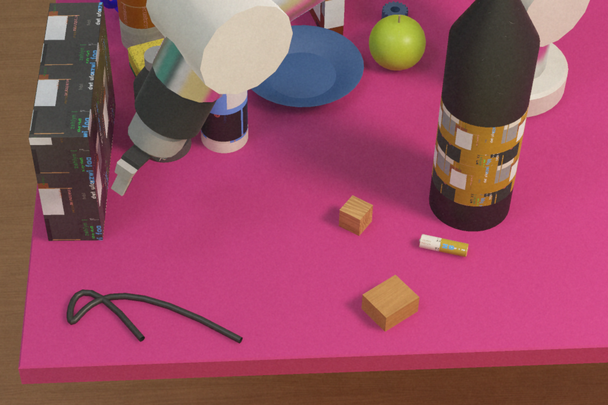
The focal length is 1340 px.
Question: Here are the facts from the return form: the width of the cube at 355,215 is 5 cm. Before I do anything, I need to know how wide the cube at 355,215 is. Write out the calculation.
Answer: Actual span = 5.0 cm (given)
There's nothing to calculate: the width is 5.0 cm.
